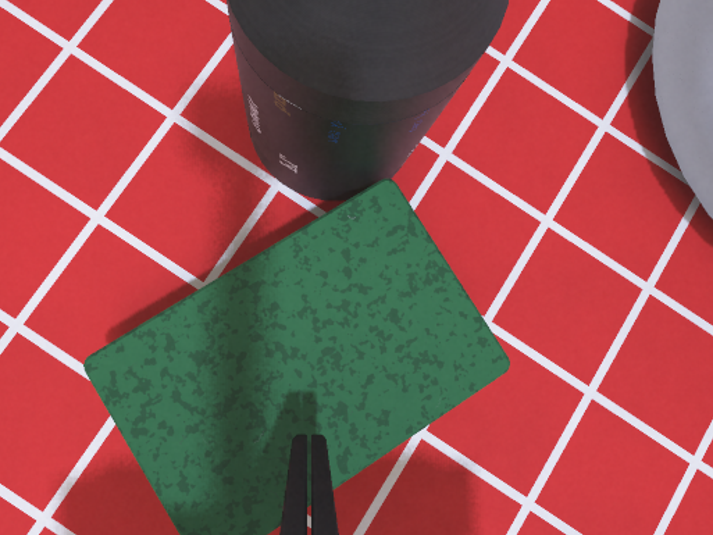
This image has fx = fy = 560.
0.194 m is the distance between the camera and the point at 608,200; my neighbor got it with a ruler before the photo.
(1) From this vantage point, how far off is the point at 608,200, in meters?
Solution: 0.194 m
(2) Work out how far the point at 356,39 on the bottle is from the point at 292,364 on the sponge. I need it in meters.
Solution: 0.088 m
